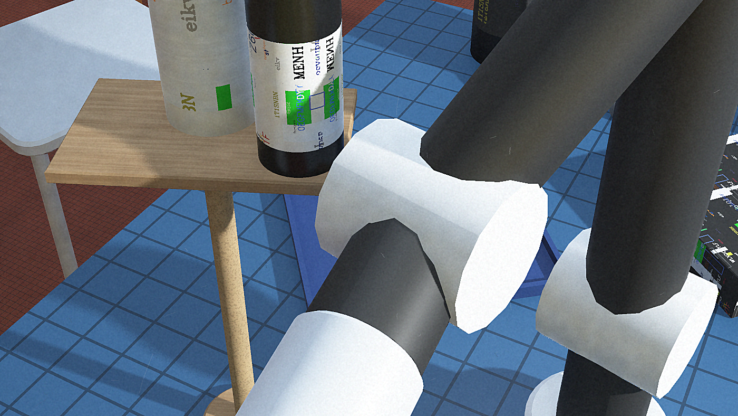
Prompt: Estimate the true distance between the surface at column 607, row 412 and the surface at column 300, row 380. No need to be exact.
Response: 11 inches.

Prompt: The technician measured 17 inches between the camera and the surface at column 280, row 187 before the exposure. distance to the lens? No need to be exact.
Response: 17 inches.

